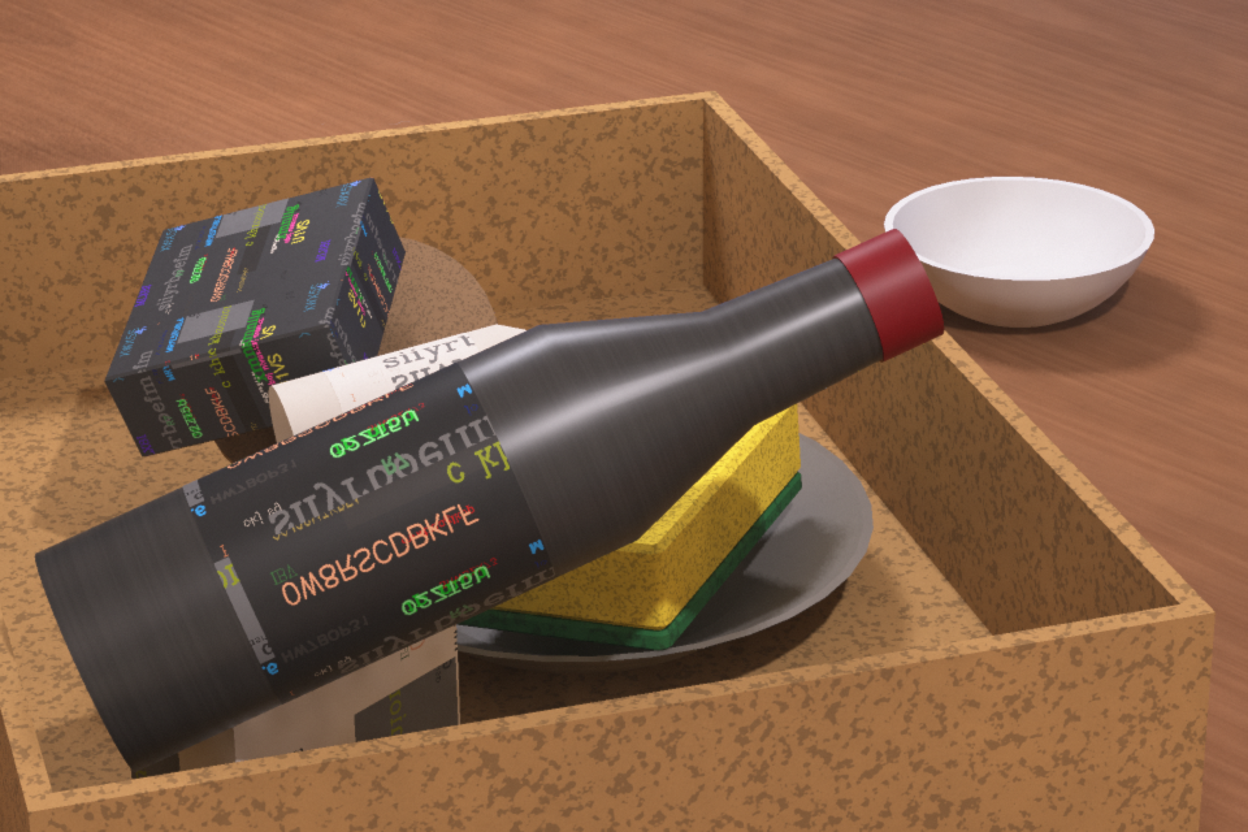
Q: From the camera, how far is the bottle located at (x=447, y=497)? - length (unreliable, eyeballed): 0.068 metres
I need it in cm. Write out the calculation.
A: True span ≈ 23.1 cm
Endpoints: (77, 666), (927, 276)
Apparent span = sqrt((927 - 77)^2 + (666 - 276)^2) = 935 px
Focal length ≈ 3310 px
Distance = focal length * true span / apparent span = 3310 * 23.1 / 935 = 81.8 cm
